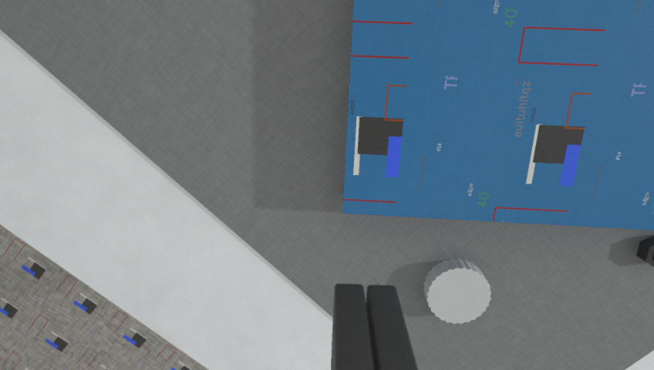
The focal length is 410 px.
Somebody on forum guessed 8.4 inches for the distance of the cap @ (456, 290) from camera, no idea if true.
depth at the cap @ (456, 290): 9.7 inches
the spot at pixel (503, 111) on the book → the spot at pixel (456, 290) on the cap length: 4.3 inches
